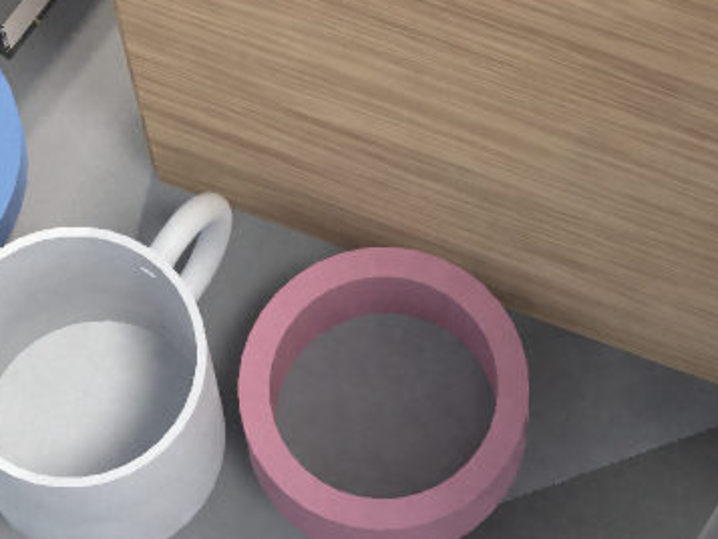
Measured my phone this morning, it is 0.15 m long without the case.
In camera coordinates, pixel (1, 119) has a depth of 1.5 m.
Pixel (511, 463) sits 1.5 m from the camera.
